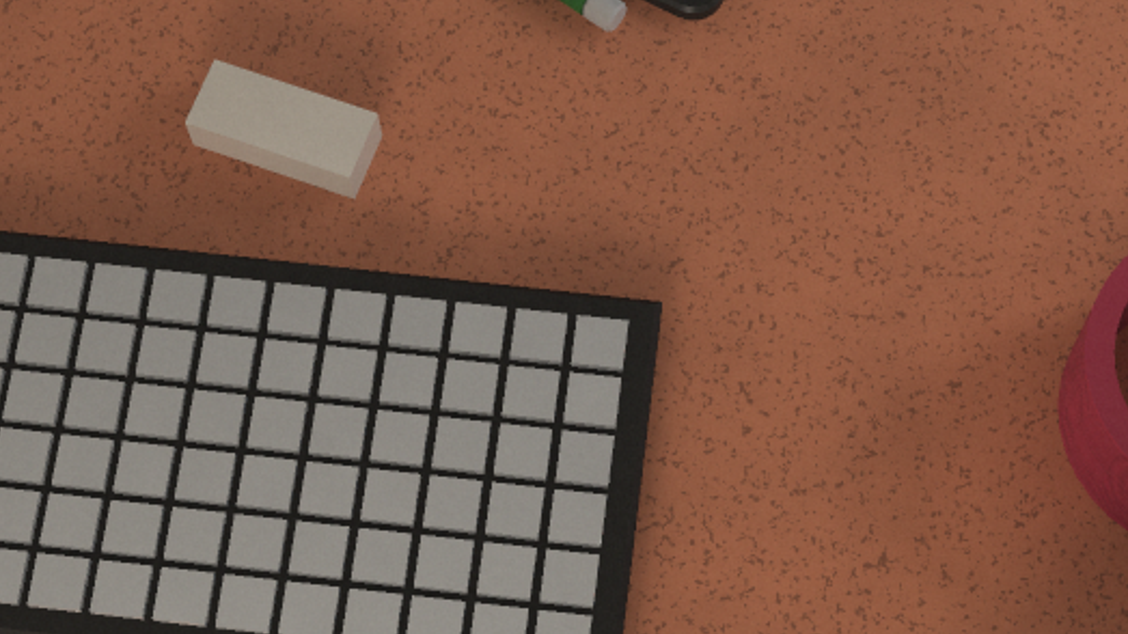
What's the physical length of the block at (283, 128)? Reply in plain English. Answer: The span of the block at (283, 128) along its longest direction is 0.06m.
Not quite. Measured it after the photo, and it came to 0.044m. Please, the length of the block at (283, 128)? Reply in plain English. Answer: The span of the block at (283, 128) along its longest direction is 0.044m.
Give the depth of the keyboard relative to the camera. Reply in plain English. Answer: The z-distance from the camera to the keyboard is 0.559m.
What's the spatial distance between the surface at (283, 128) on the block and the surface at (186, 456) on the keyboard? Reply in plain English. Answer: The surface at (283, 128) on the block and the surface at (186, 456) on the keyboard are 0.084m apart.
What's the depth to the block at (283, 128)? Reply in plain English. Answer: The block at (283, 128) has a depth from the camera of 0.586m.
